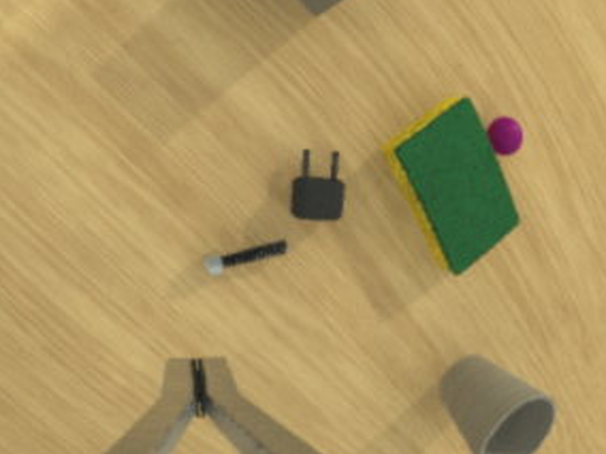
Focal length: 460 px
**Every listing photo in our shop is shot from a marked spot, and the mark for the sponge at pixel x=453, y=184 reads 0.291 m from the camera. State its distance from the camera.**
0.291 m

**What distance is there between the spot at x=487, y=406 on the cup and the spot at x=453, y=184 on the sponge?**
About 0.154 m

